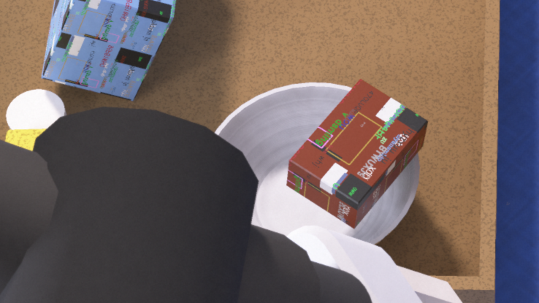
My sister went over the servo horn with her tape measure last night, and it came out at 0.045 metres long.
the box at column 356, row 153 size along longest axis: 0.08 metres
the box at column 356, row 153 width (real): 0.06 metres
